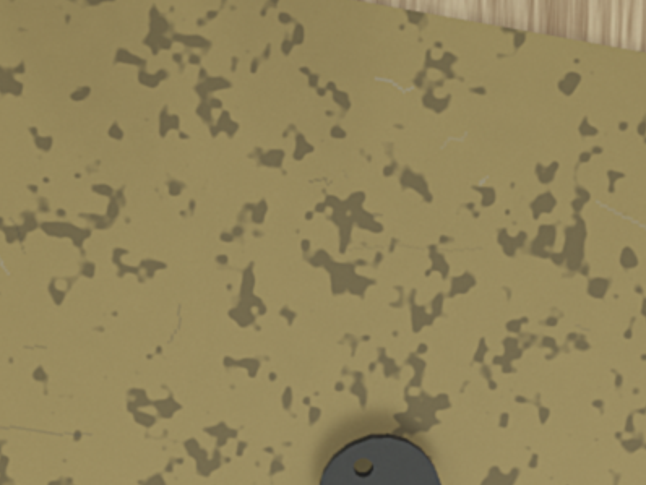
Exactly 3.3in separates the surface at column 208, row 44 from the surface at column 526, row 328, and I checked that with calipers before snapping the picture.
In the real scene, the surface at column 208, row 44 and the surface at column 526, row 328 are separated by 3.3in, point to point.
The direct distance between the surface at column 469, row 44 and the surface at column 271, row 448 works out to 3.5in.
